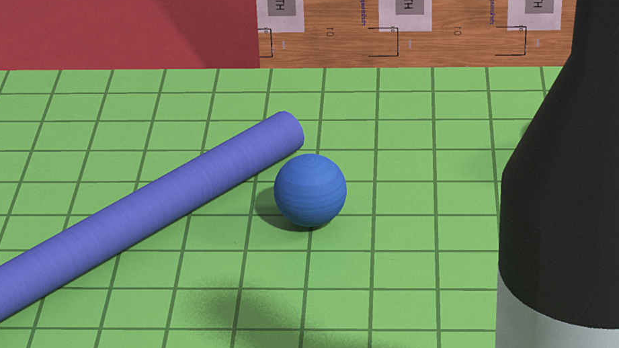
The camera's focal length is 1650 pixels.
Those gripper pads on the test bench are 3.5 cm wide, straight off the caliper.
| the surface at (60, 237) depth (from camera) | 85.8 cm |
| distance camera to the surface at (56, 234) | 90.6 cm |
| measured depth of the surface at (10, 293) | 82.9 cm |
